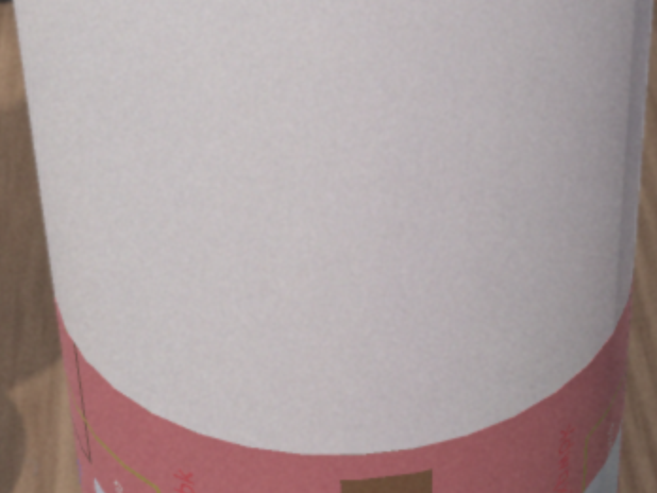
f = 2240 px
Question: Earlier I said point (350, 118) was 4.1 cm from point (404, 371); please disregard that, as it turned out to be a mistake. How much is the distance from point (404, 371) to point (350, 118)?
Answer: Approx. 4.3 cm.

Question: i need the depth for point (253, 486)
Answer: Approx. 31.4 cm.

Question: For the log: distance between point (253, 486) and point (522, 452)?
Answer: Approx. 3.8 cm.

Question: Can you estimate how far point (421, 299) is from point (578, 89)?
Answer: Approx. 3.4 cm.

